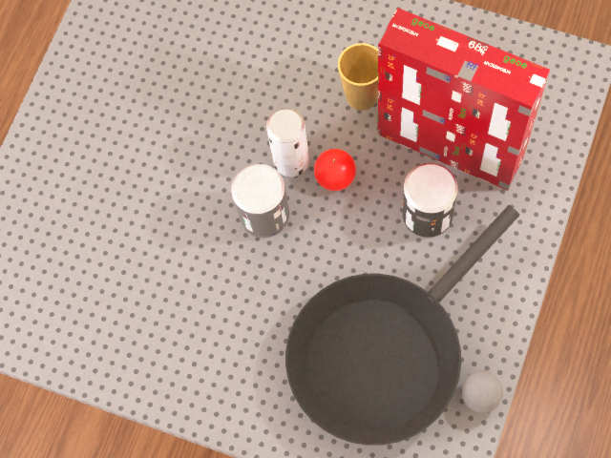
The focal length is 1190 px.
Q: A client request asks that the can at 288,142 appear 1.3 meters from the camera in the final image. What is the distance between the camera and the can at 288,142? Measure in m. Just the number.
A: 1.64
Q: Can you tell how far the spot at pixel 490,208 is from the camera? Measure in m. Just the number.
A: 1.73
